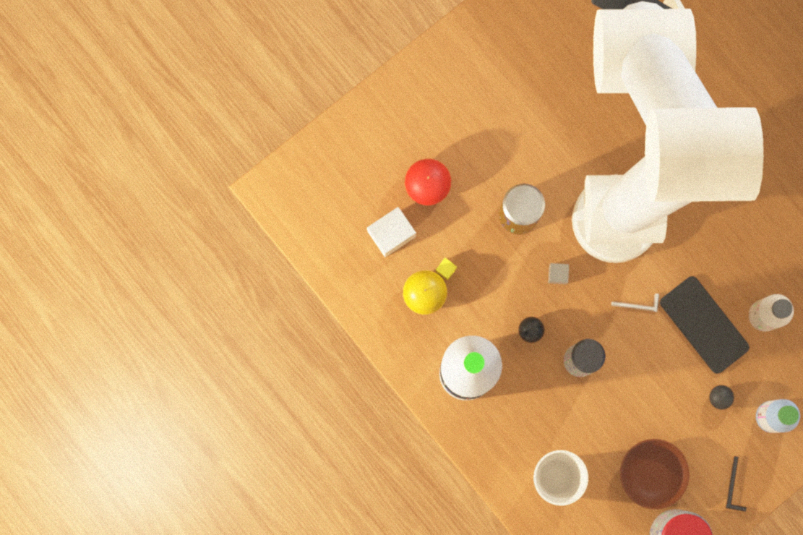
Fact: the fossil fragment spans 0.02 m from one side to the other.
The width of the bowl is 0.11 m.
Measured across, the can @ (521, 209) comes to 0.06 m.
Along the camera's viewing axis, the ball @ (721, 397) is 2.55 m out.
